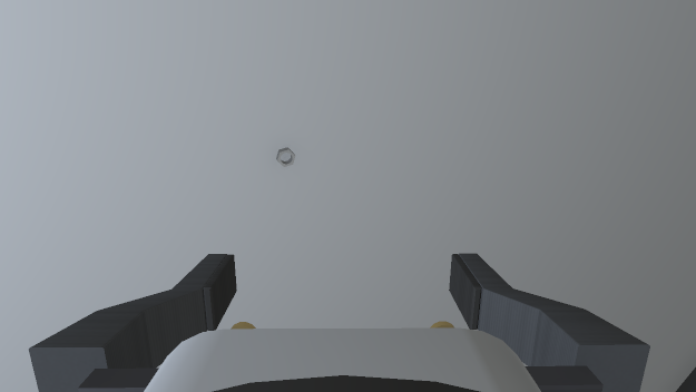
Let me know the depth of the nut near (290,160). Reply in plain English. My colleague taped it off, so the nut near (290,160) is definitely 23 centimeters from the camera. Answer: No need to estimate: it's 23 centimeters.
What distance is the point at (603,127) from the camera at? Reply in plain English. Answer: 29.7 centimeters from the camera.
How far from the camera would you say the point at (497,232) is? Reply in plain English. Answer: The depth is 30.8 centimeters.
